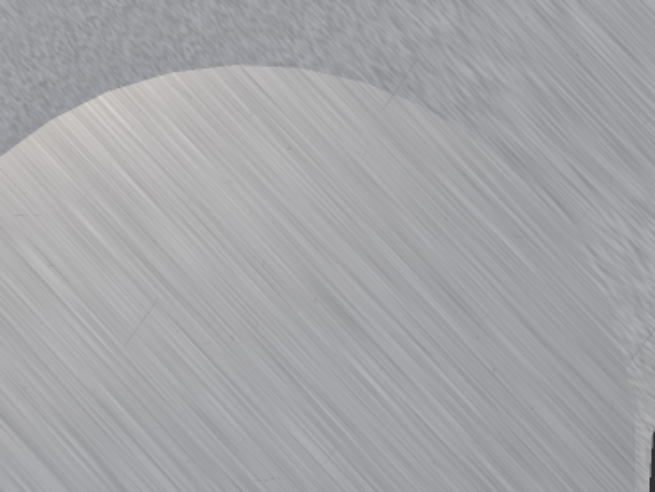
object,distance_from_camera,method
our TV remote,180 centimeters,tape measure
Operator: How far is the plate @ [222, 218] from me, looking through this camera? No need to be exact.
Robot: 18 centimeters.
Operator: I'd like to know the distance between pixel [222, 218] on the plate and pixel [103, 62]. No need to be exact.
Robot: 4 centimeters.
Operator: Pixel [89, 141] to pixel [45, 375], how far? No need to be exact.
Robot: 4 centimeters.
